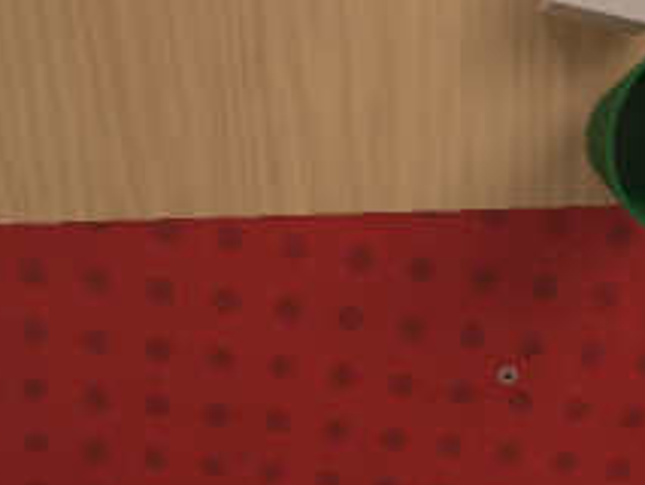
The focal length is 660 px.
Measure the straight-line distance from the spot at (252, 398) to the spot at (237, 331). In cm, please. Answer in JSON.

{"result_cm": 4}

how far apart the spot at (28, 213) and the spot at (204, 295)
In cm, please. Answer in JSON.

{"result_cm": 10}

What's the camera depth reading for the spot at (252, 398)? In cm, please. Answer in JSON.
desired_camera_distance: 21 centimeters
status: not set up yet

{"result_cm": 41}

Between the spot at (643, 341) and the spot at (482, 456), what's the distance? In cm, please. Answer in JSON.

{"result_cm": 12}

